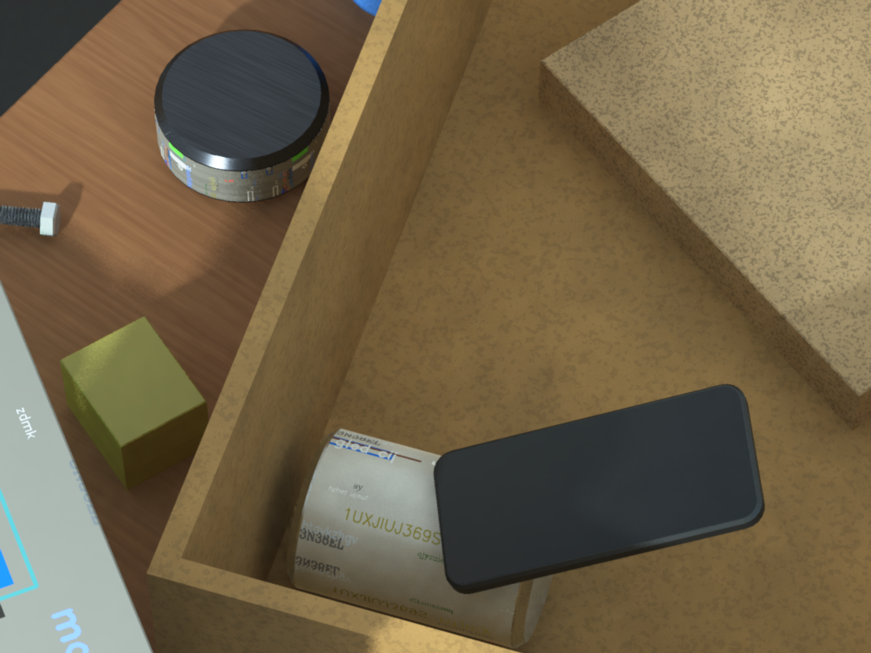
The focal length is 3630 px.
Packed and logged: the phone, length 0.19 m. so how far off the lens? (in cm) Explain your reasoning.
Real size ~ 19.0 cm (your figure)
Opposite edges: (439, 526), (756, 451)
Size in pixels = sqrt((756 - 439)**2 + (526 - 451)**2) = 326 px
Distance = focal length * real size / size in pixels = 3630 * 19.0 / 326 = 211.6 cm
